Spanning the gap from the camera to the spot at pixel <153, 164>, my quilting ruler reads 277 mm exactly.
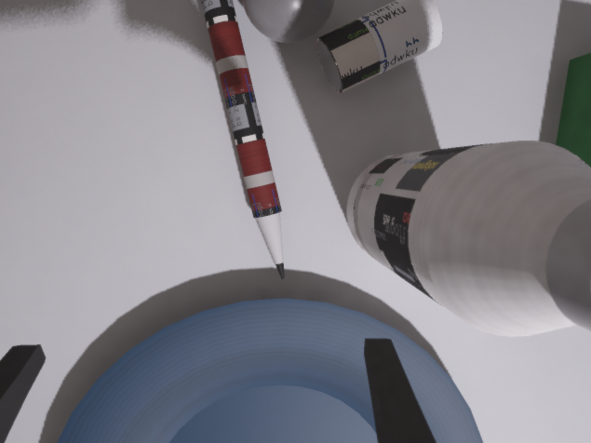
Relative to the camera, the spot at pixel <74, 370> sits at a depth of 285 mm.
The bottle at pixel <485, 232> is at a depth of 143 mm.
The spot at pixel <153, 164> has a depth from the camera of 277 mm.
